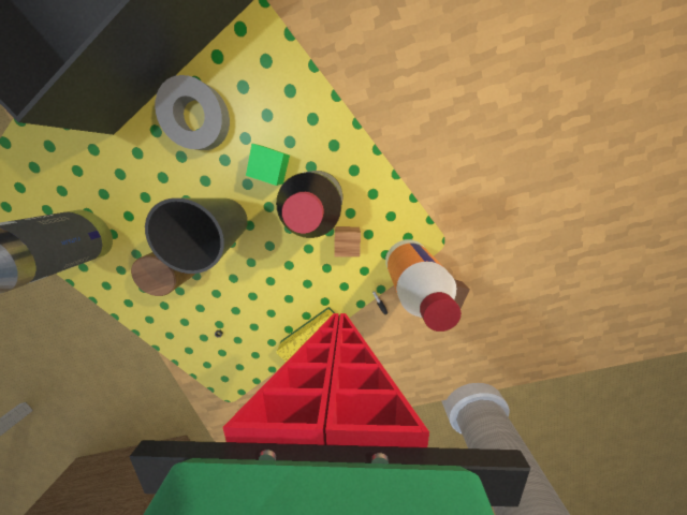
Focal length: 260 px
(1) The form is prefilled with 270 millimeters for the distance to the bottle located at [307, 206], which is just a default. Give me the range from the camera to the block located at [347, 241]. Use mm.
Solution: 296
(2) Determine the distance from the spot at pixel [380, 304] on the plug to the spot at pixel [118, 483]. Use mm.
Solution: 1618
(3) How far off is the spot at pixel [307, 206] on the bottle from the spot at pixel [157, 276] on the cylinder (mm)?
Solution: 215
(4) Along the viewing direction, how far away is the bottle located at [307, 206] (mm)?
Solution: 193
